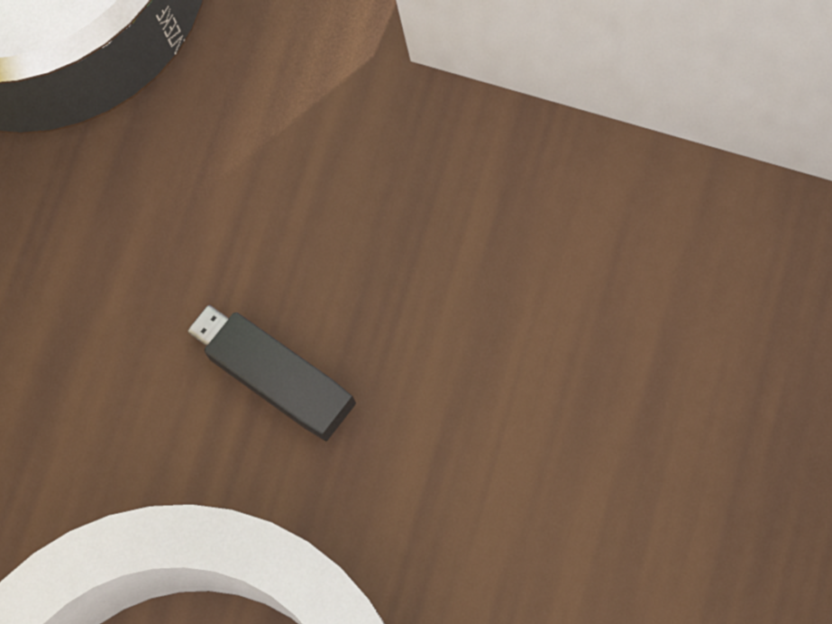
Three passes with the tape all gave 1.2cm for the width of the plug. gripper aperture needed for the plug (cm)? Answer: 1.2cm, as you mentioned.
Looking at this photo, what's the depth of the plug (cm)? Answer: It's 39.1cm away.
